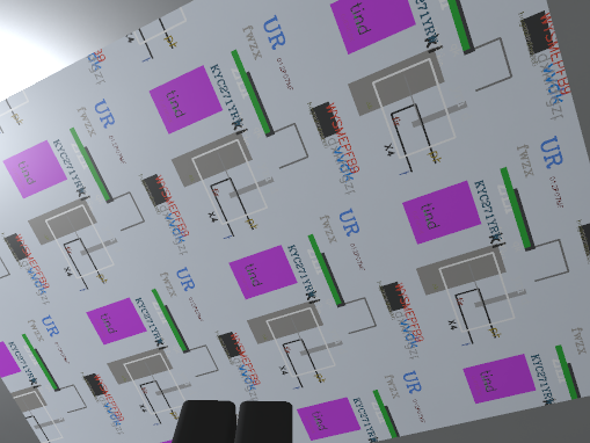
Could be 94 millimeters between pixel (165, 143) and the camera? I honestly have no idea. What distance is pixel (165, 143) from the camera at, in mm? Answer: 195 millimeters.
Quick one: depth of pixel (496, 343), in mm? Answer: 197 millimeters.
